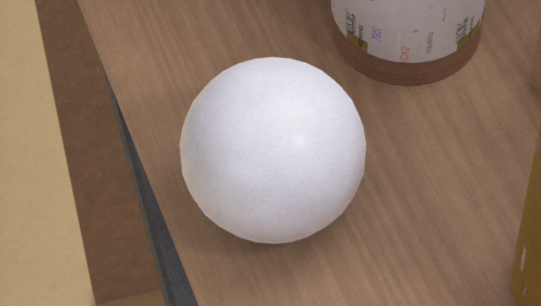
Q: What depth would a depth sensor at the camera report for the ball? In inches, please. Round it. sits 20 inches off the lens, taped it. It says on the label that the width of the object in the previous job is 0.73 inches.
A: 20
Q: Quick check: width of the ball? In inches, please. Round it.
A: 2
